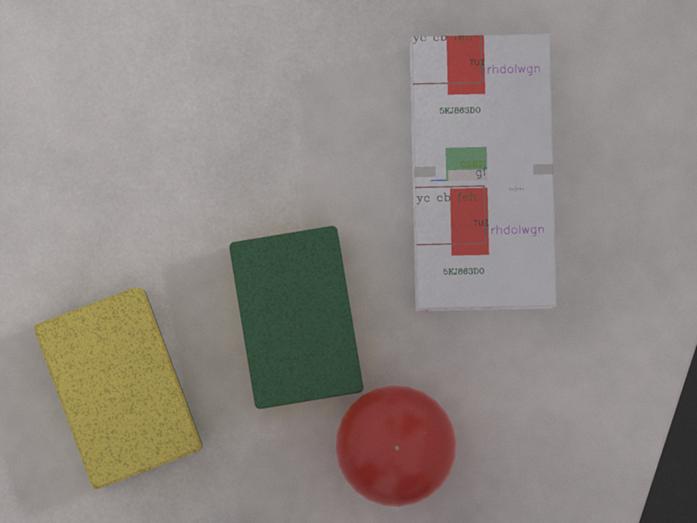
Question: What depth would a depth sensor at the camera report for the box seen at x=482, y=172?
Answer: About 1.48 m.

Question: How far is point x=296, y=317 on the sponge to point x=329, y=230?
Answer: About 0.06 m.

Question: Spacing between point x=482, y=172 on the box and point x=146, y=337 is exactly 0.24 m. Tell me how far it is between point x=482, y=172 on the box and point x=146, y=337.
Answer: 0.24 m.

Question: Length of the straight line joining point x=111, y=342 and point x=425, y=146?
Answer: About 0.24 m.

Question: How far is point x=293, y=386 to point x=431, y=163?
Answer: About 0.17 m.

